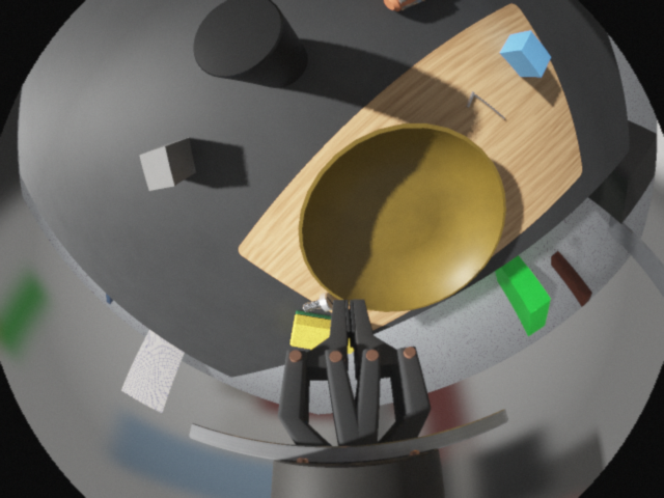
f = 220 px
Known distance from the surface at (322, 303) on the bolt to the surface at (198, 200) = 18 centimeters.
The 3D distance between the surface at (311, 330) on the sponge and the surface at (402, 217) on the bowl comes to 18.4 centimeters.
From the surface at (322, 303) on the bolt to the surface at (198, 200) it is 18 centimeters.
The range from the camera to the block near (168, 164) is 13.5 centimeters.
